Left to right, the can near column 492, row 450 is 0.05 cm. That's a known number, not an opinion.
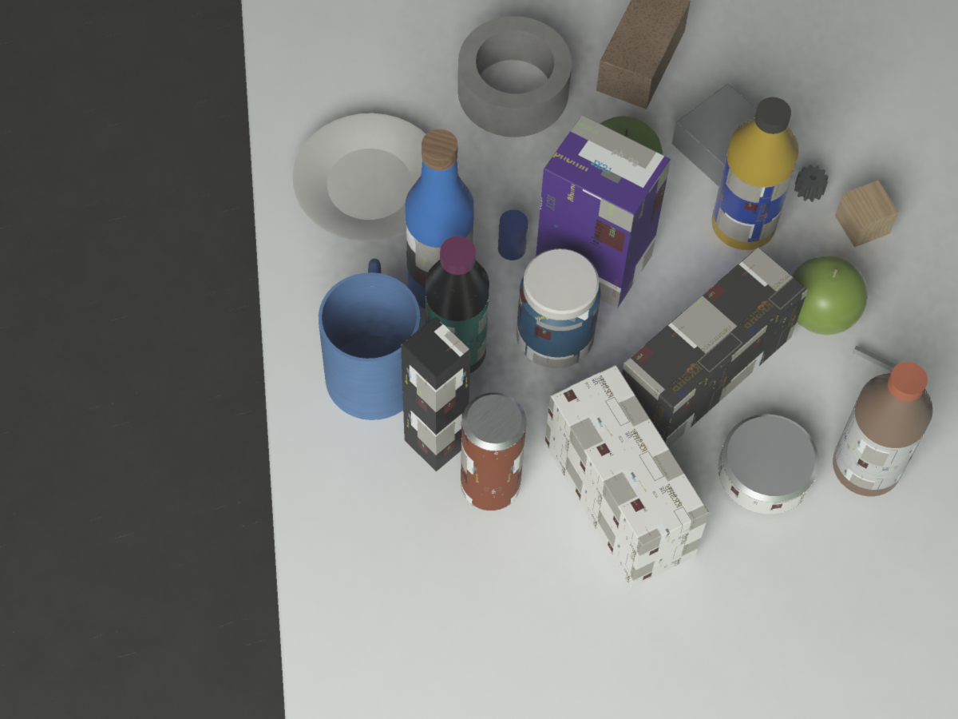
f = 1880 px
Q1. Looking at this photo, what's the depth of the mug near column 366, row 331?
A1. 1.72 metres

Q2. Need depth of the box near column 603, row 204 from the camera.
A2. 1.62 metres

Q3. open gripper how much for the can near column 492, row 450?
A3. That 0.05 cm doesn't fit this picture. I'd estimate 0.05 metres.

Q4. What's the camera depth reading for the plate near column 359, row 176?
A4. 1.81 metres

